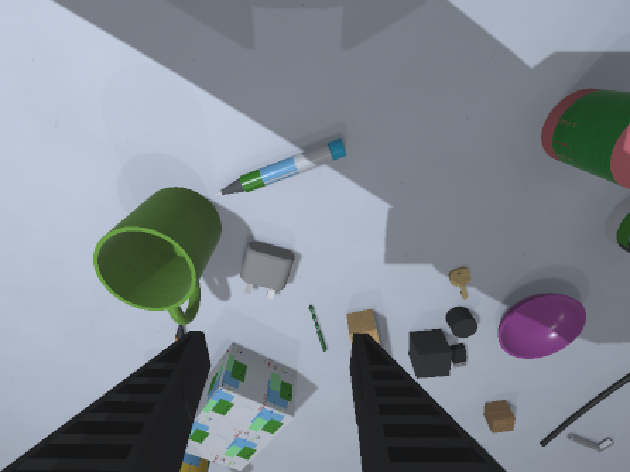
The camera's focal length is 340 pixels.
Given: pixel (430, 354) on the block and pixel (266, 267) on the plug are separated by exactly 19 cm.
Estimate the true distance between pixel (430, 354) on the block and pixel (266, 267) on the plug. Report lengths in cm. 19 cm
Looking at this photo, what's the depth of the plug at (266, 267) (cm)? 30.9 cm
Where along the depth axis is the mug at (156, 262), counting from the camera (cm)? 30.2 cm
